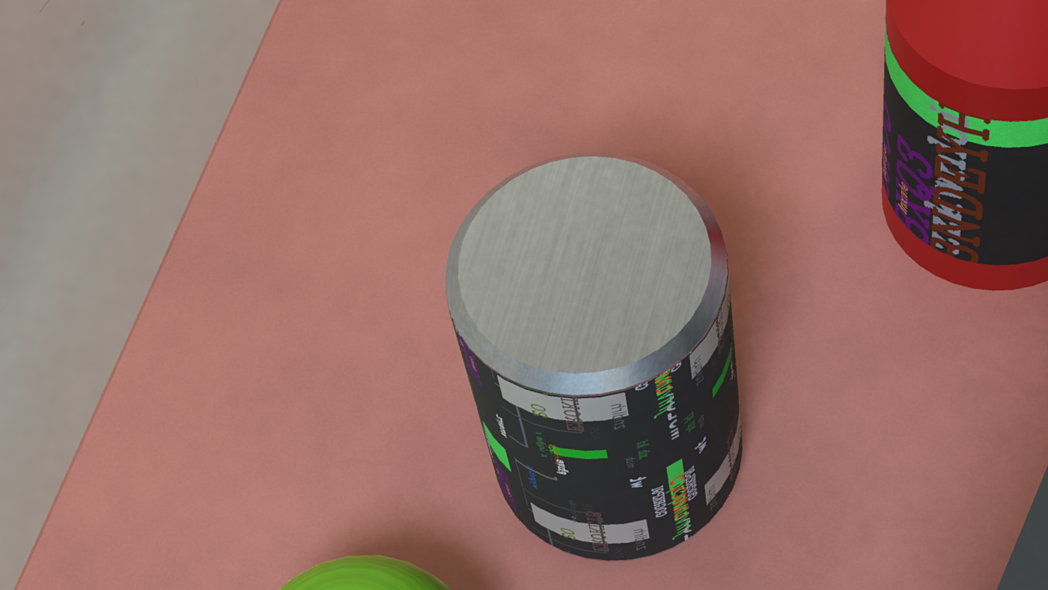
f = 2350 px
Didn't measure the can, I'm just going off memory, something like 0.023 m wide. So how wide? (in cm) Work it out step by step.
Depth ≈ 62.2 cm
Edge pixels: (466, 368), (734, 346)
Span in pixels = √((734 - 466)² + (368 - 346)²) = 269 px
Actual span = depth × span in pixels / focal length = 62.2 × 269 / 2350 = 7.1 cm
